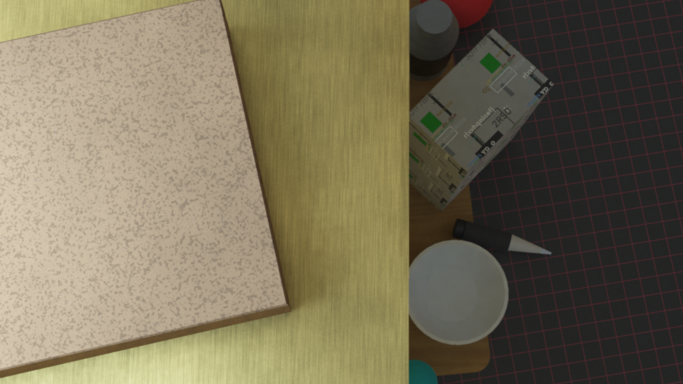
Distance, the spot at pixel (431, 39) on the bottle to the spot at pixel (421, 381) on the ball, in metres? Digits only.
0.288
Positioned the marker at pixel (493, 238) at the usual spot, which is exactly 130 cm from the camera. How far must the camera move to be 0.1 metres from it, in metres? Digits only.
1.2
